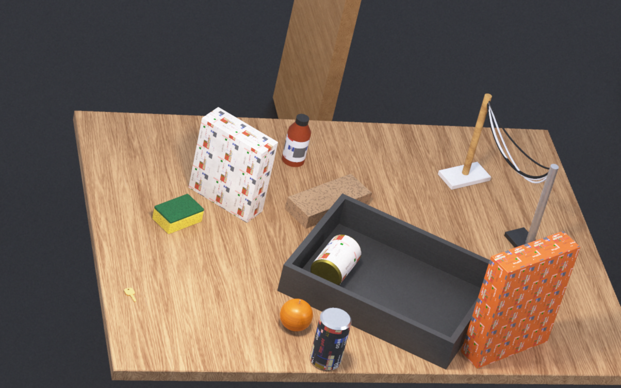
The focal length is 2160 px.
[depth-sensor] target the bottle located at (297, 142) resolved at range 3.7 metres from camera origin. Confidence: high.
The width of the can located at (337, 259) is 0.05 metres.
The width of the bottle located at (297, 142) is 0.04 metres.
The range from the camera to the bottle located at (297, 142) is 3.7 metres.
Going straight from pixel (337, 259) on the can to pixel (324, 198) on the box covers 0.19 metres.
